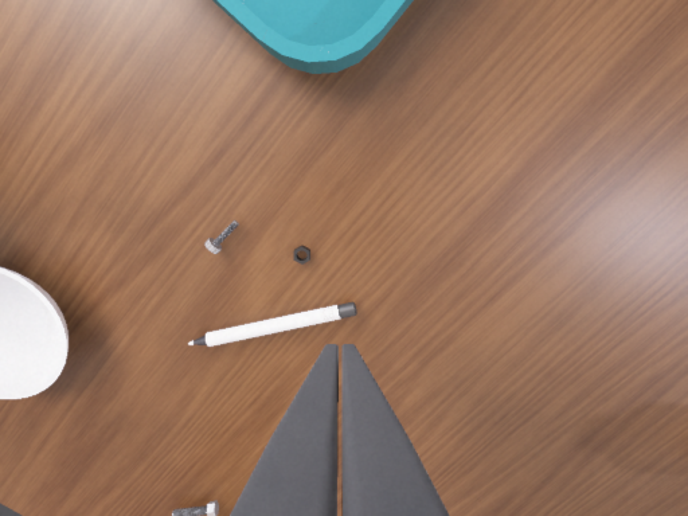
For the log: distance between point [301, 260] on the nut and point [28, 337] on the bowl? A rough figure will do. The distance from point [301, 260] on the nut to point [28, 337] on the bowl is 7 inches.
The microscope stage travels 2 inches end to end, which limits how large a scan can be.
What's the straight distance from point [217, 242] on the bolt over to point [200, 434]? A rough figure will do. Point [217, 242] on the bolt and point [200, 434] are 6 inches apart.
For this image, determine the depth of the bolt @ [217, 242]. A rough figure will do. The bolt @ [217, 242] is at a depth of 9 inches.
